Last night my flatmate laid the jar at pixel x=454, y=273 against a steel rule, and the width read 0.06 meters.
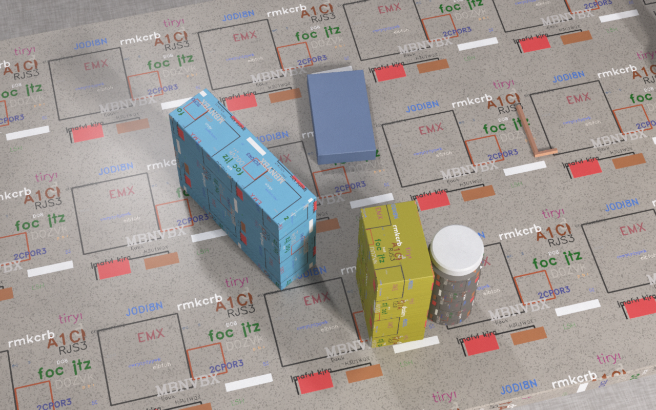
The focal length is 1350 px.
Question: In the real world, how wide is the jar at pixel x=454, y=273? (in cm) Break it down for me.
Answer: True span ≈ 6.0 cm (your figure)
So the width is 6.0 cm.
